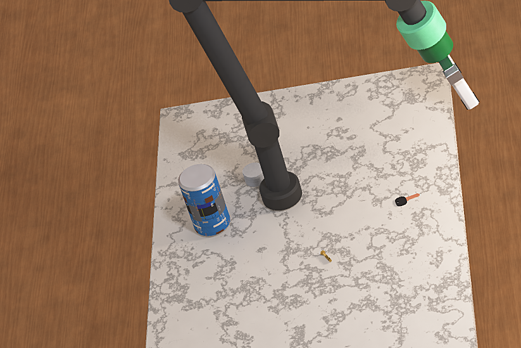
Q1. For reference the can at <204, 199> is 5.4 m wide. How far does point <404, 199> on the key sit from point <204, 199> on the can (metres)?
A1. roughly 0.35 m

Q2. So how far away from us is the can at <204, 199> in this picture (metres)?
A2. Roughly 3.39 m.

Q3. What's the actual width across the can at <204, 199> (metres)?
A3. It looks closer to 0.06 m, so I'd double-check that 5.4 m.

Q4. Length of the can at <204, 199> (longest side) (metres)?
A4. 0.13 m or so.

